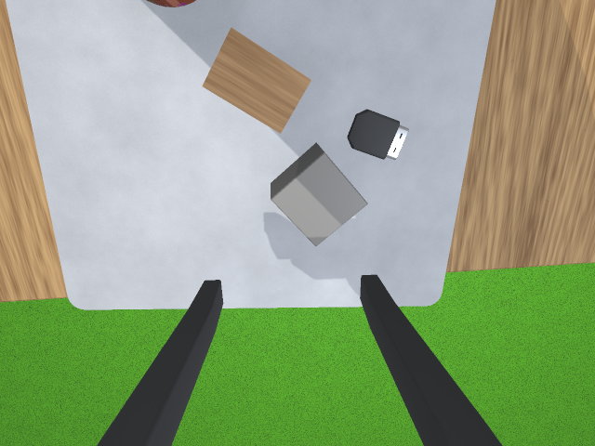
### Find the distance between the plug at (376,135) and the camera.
10.5 inches

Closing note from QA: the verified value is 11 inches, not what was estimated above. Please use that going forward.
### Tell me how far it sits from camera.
11 inches

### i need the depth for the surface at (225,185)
11.7 inches

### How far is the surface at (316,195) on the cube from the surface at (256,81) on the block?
3.3 inches

